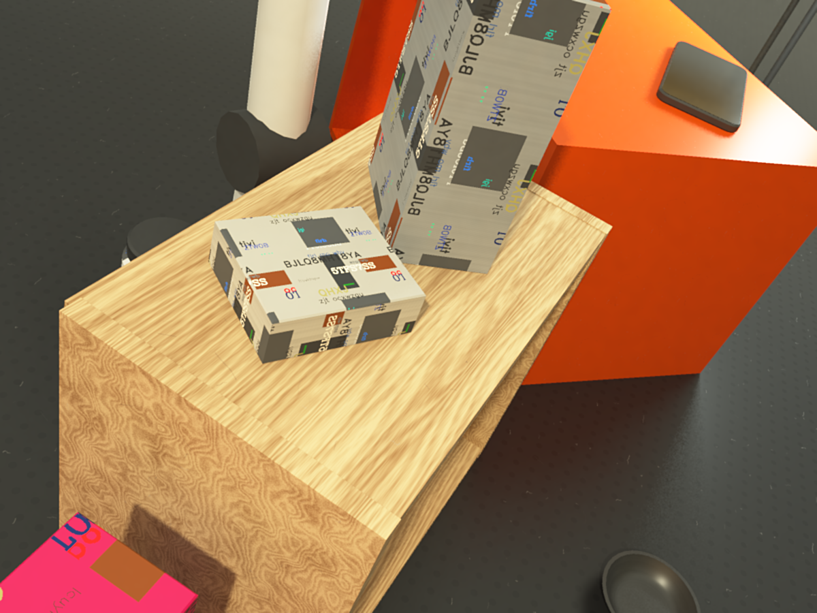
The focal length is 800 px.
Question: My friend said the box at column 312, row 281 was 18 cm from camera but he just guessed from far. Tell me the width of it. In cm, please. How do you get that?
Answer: Depth ~ 39.0 cm
Edges: (226, 295), (398, 258)
Span in pixels = sqrt((398 - 226)**2 + (295 - 258)**2) = 176 px
True span = depth * span in pixels / focal length = 39.0 * 176 / 800 = 8.6 cm
